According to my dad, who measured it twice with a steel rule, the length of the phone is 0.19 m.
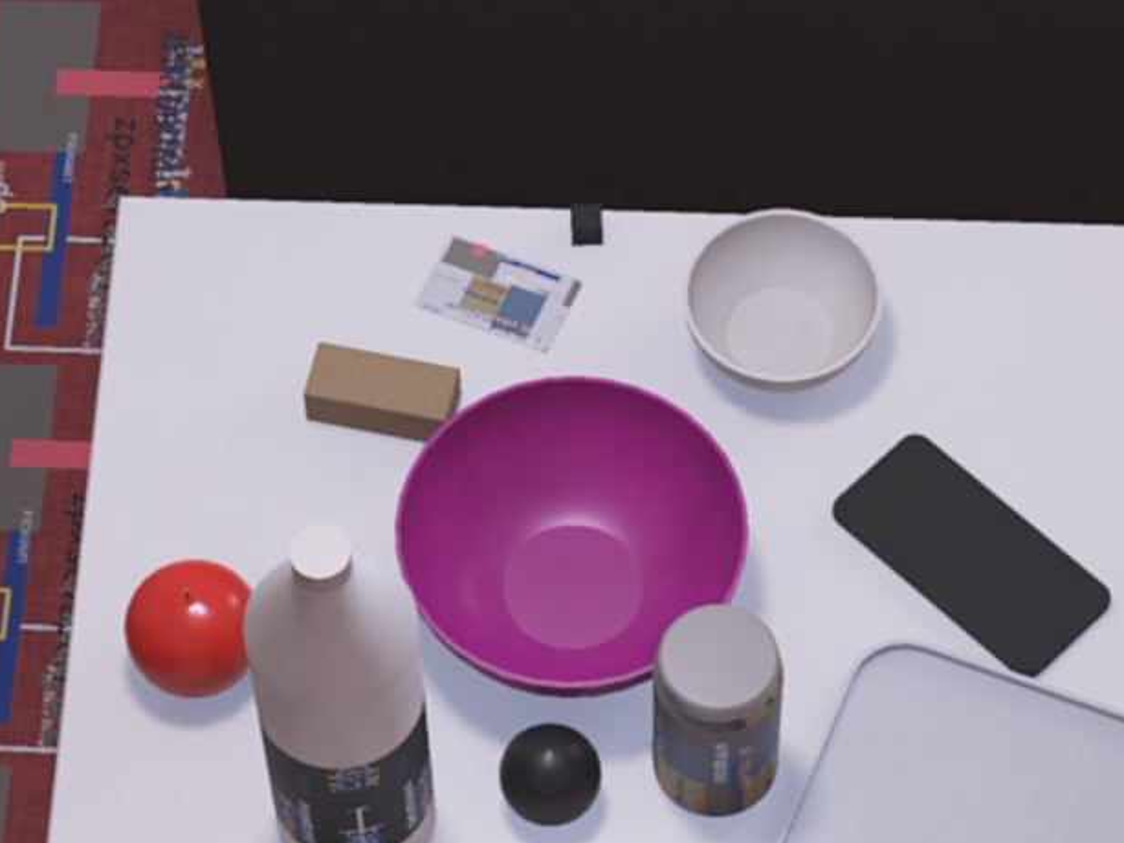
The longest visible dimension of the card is 0.1 m.
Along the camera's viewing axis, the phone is 3.01 m out.
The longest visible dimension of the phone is 0.19 m.
